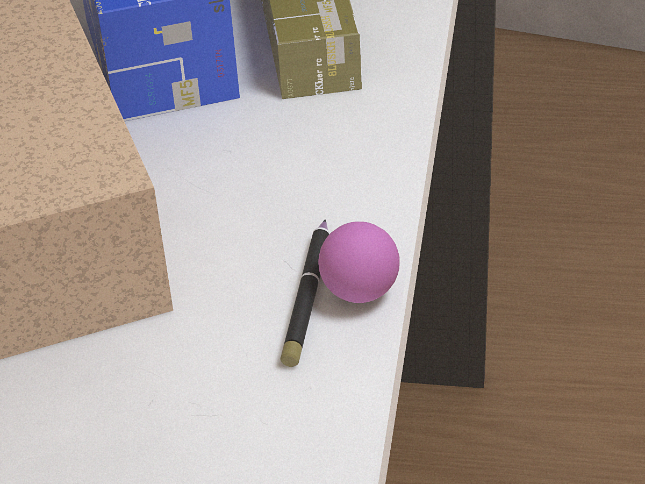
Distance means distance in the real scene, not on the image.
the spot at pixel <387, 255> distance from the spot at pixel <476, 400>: 0.927 m
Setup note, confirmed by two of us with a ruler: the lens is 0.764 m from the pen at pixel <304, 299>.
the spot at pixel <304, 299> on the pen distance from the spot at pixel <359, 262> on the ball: 0.037 m
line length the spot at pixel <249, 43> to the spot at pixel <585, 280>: 0.919 m
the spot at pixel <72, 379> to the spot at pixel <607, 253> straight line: 1.166 m
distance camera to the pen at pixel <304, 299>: 0.764 m
